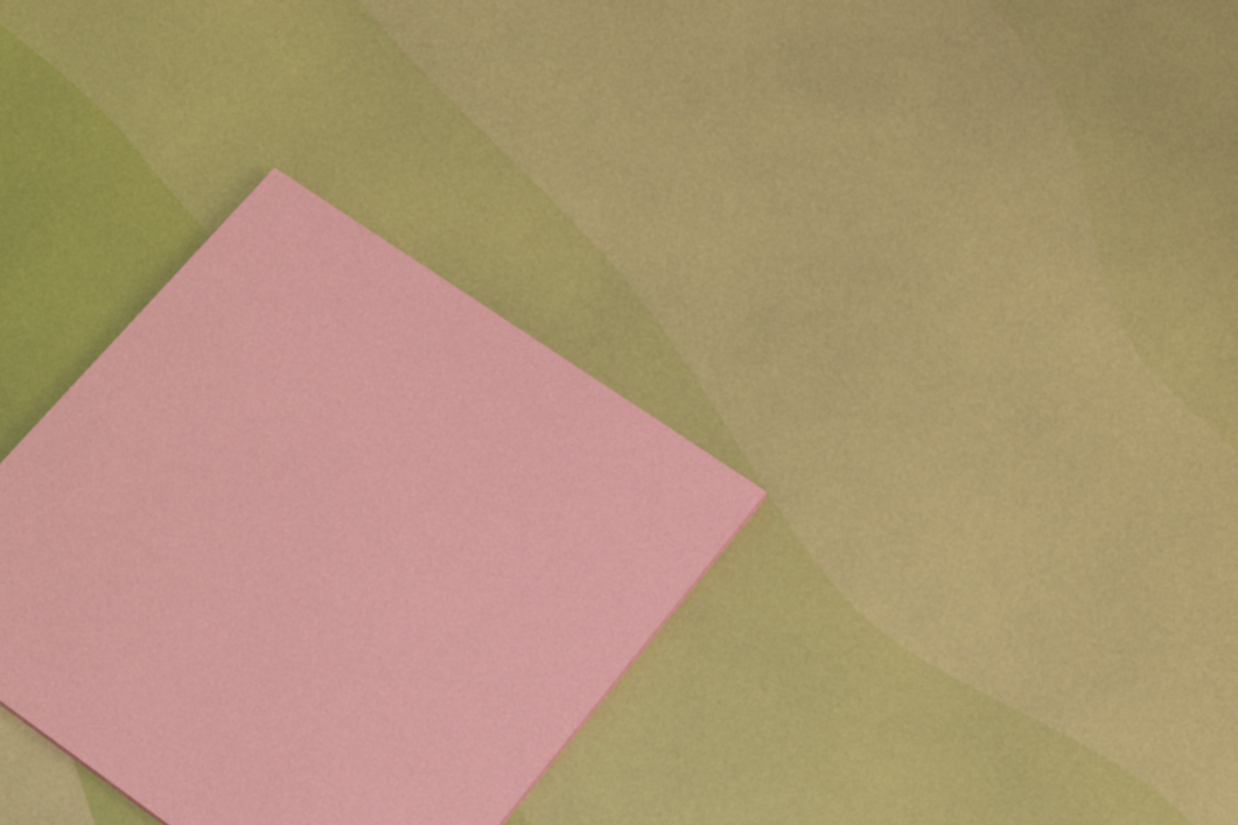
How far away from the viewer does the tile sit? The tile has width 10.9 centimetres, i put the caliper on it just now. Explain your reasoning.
Real size = 10.9 cm (given)
Endpoints: (81, 376), (572, 737)
Size in the image = √((572 - 81)² + (737 - 376)²) = 609 px
Focal length ≈ 3190 px
Distance = focal length × real size / size in the image = 3190 × 10.9 / 609 = 57.1 cm
